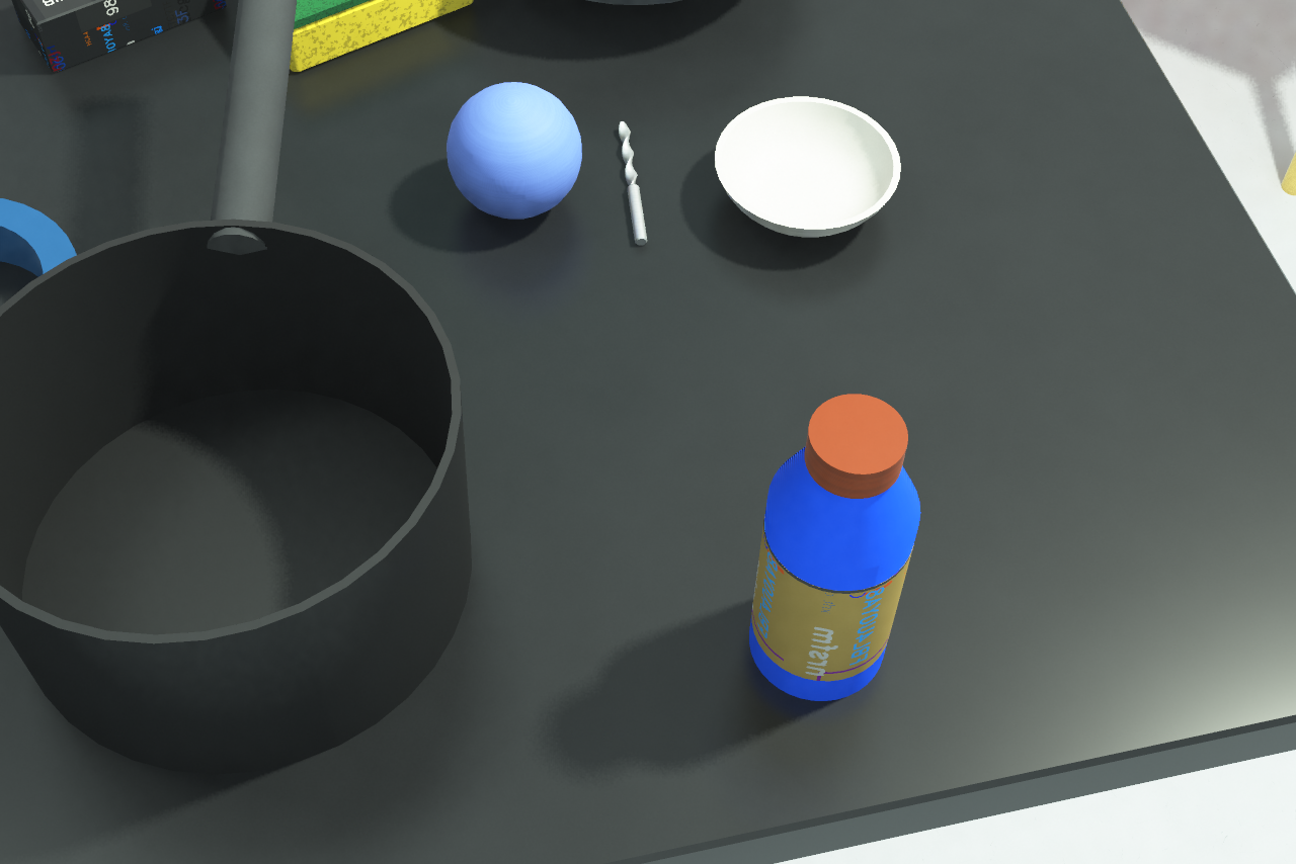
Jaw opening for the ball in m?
0.055
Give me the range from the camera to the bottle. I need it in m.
0.529
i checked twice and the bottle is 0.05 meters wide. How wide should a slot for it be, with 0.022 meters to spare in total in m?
0.072
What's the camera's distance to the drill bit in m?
0.79
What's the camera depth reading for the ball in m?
0.738
